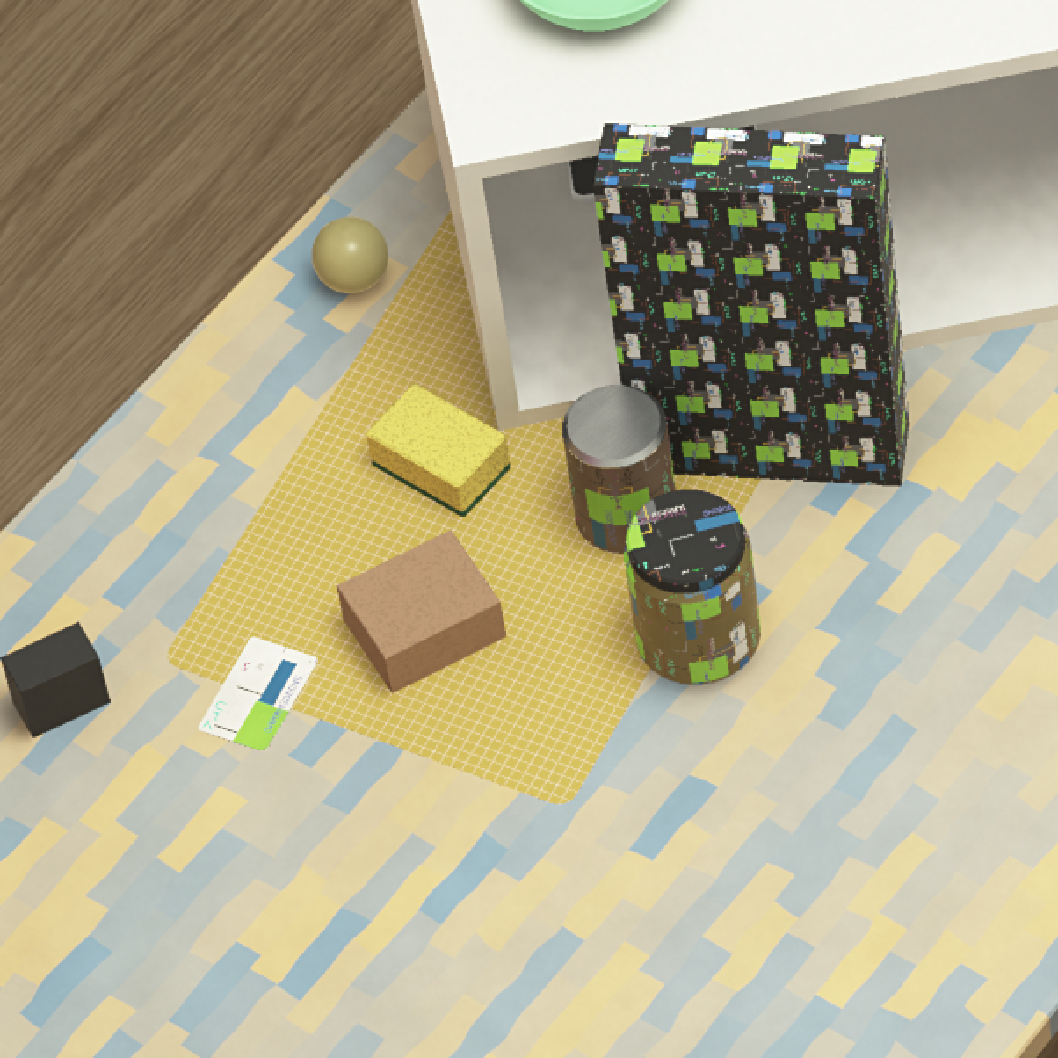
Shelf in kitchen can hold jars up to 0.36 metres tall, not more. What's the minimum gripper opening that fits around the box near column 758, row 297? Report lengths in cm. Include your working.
Distance ≈ 444.8 cm
Opposite edges: (613, 317), (896, 292)
Apparent span = √((896 - 613)² + (317 - 292)²) = 284 px
Focal length ≈ 6390 px
True span = distance × apparent span / focal length = 444.8 × 284 / 6390 = 19.8 cm
